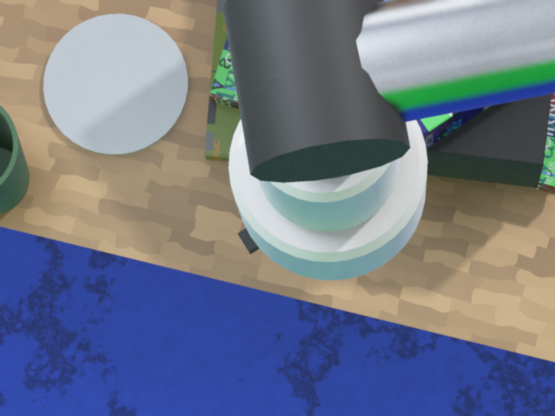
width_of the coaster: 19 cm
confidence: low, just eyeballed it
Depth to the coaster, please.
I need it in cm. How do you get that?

Real size: about 9.1 cm
Edges: (44, 84), (187, 84)
Apparent size = 187 - 44 = 143 px
Focal length: about 2160 px
Depth = focal length * real size / apparent size = 2160 * 9.1 / 143 = 137.5 cm
